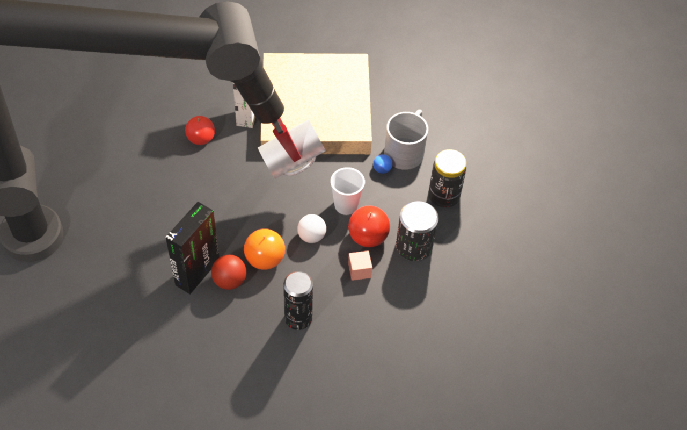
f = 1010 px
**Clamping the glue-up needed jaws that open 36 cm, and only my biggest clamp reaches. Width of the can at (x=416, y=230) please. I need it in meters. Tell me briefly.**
Around 0.07 meters across.

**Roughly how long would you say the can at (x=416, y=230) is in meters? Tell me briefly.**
I'd say 0.12 meters.

